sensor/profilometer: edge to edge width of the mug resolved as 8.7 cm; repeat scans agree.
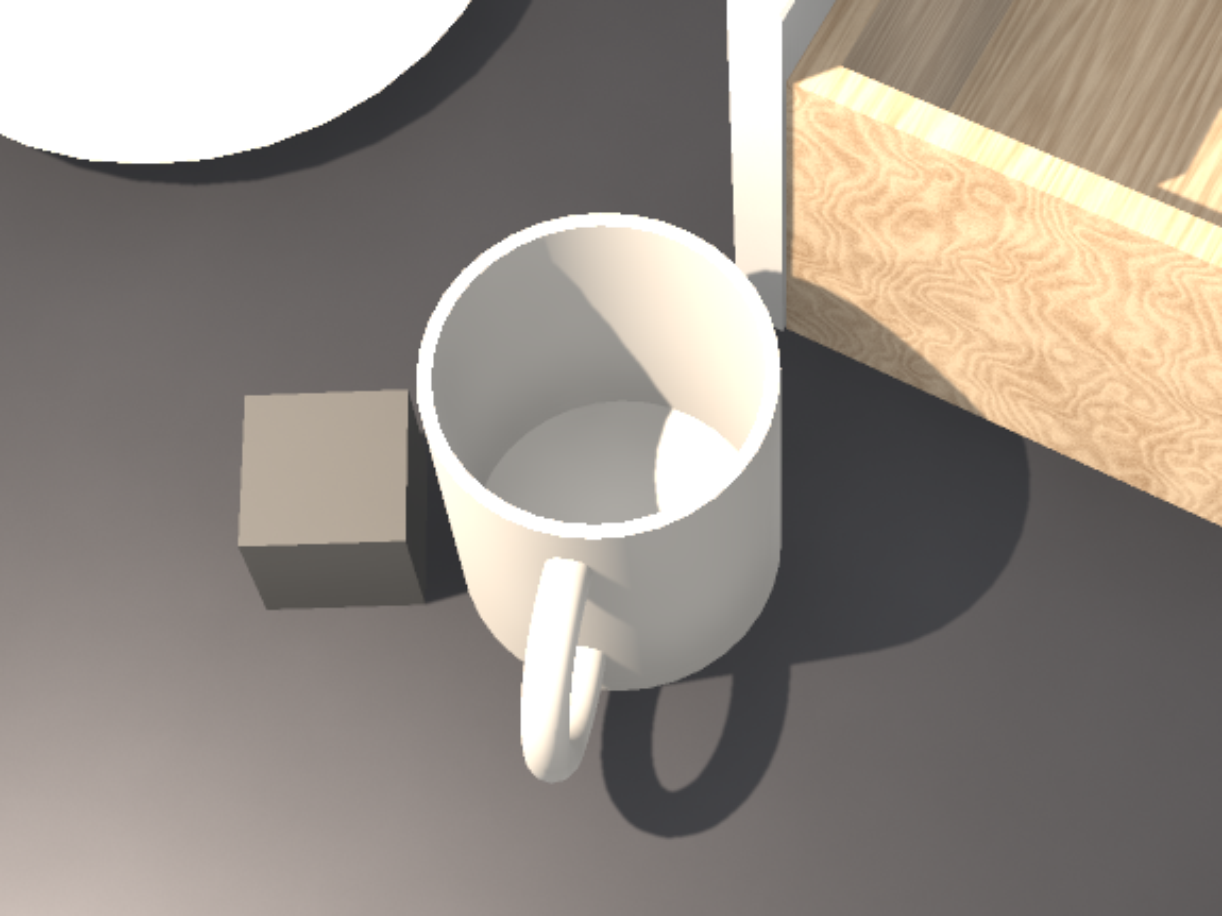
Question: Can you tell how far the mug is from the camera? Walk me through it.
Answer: Real size ≈ 8.7 cm (from the question)
Edges: (451, 529), (779, 439)
Apparent size = √((779 − 451)² + (529 − 439)²) = 340 px
Focal length ≈ 2790 px
Distance from the camera = focal length × real size / apparent size = 2790 × 8.7 / 340 = 71.4 cm
